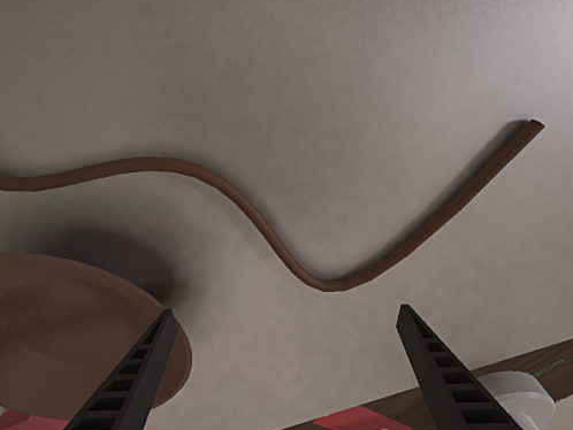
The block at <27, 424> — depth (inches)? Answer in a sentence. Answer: The depth is 8.5 inches.
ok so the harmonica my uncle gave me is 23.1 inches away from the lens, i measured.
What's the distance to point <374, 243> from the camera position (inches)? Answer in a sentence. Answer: Point <374, 243> sits about 6.9 inches away.
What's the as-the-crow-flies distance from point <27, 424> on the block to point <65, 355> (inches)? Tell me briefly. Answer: Somewhere around 2.8 inches.
